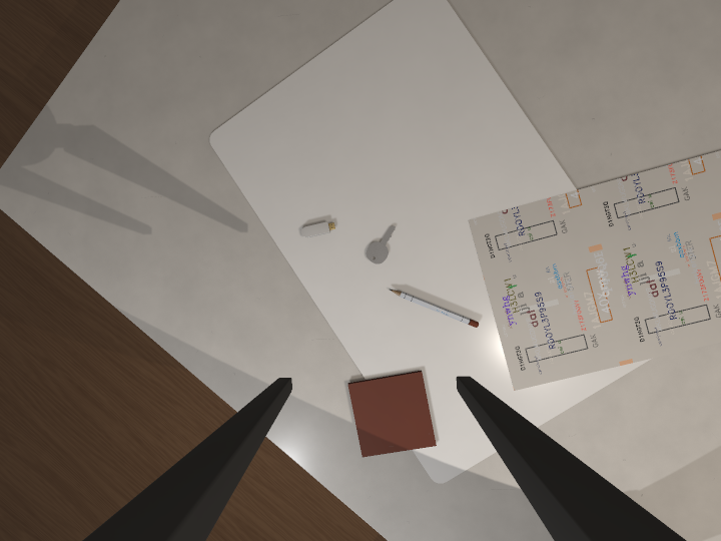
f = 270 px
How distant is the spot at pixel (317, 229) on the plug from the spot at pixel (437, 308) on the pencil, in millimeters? 170
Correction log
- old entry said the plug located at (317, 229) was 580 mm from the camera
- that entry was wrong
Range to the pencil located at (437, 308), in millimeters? 324
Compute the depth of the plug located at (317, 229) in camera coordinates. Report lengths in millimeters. 331
